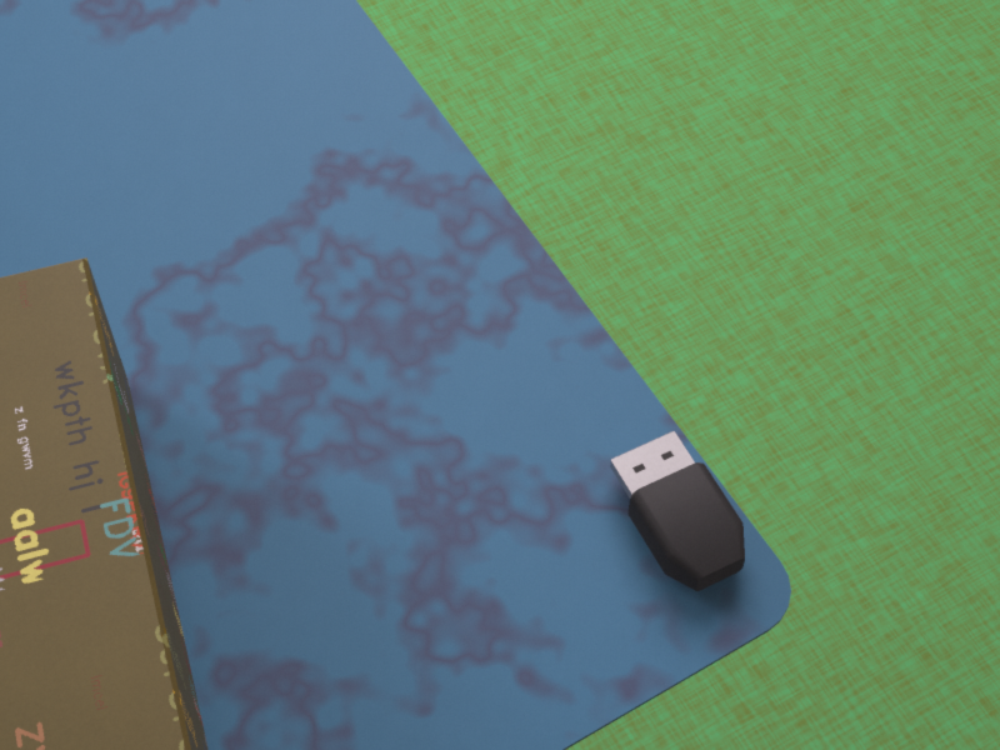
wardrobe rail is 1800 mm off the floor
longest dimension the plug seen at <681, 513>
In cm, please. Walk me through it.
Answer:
Distance ~ 32.5 cm
Edges: (641, 447), (723, 579)
Span in the image = sqrt((723 - 641)**2 + (579 - 447)**2) = 155 px
Focal length ~ 1730 px
True span = distance * span in the image / focal length = 32.5 * 155 / 1730 = 2.9 cm
